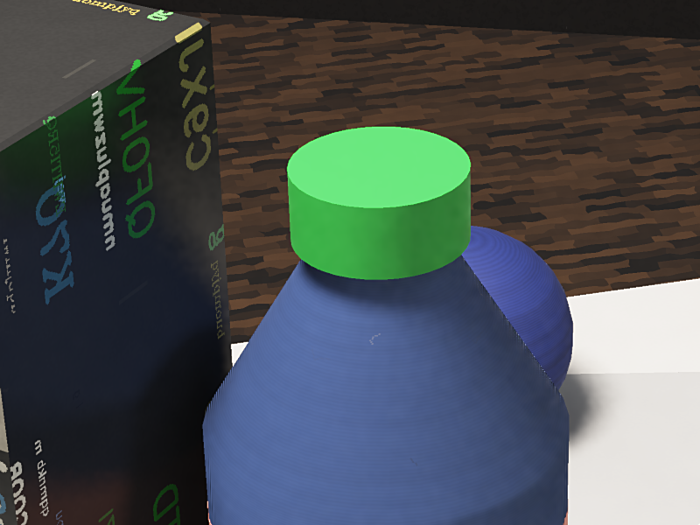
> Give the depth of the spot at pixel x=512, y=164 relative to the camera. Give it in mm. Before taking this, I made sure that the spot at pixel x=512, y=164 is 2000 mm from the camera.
2000 mm
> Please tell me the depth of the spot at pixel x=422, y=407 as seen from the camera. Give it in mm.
268 mm
